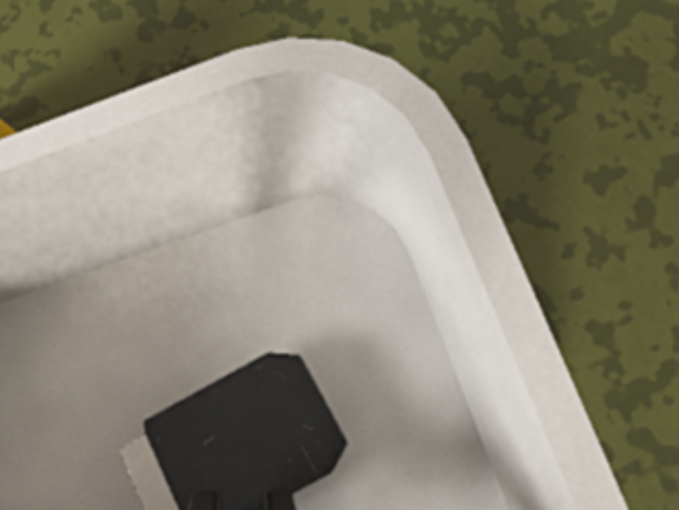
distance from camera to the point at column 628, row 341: 0.16 m
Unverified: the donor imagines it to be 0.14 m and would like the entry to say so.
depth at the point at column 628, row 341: 0.16 m
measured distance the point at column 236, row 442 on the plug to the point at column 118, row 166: 0.065 m
